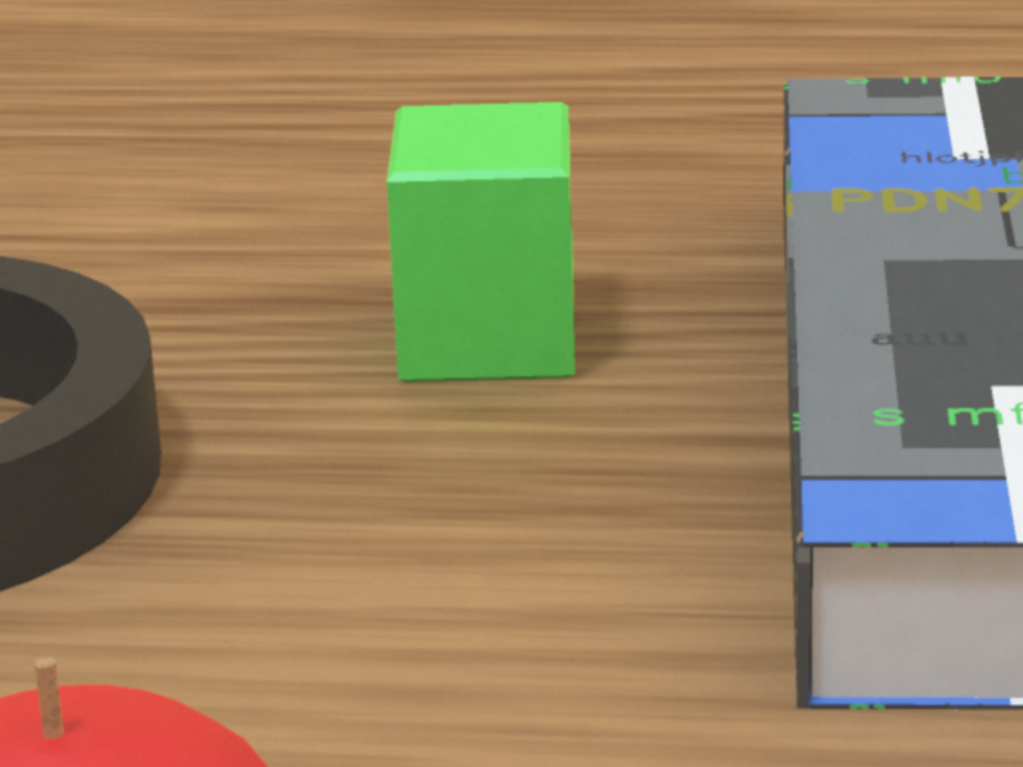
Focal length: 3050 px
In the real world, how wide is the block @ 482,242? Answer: 3.4 centimetres
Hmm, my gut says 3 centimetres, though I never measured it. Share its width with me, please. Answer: 3.4 centimetres
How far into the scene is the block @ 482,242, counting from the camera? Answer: 58.3 centimetres
